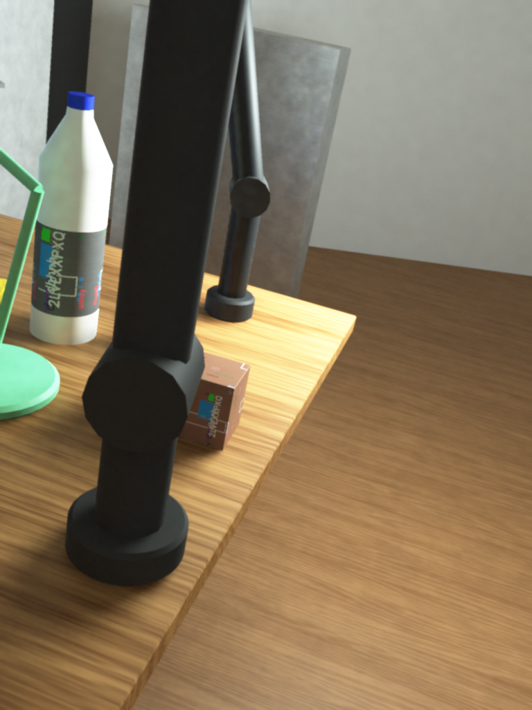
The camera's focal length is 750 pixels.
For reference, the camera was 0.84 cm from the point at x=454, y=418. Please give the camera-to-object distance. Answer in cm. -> That 0.84 cm doesn't fit this picture. I'd estimate 234 cm.
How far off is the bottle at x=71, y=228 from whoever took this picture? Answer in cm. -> 91.7 cm.
